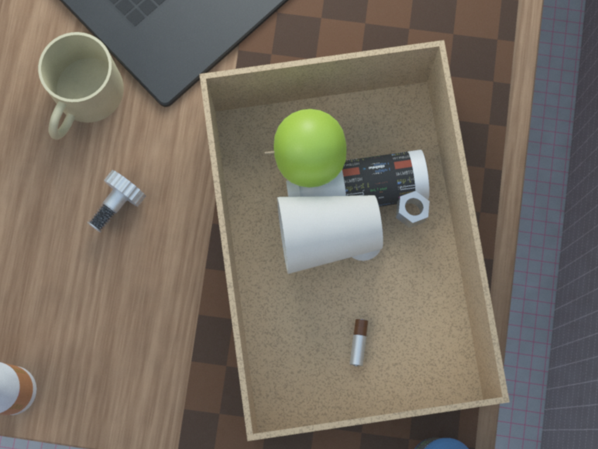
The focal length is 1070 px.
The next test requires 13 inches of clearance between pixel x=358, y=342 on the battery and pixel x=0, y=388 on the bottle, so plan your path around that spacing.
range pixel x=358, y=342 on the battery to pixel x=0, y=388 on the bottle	15 inches
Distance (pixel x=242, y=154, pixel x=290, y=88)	4 inches
